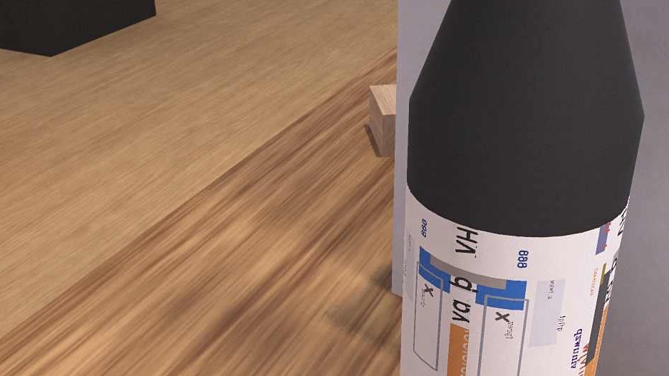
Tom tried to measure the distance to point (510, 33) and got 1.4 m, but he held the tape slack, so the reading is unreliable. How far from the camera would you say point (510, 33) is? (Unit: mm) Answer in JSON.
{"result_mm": 171}

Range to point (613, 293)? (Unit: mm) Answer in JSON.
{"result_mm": 277}

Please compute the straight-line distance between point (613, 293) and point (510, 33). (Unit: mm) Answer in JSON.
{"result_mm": 144}

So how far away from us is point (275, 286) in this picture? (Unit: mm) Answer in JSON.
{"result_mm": 362}

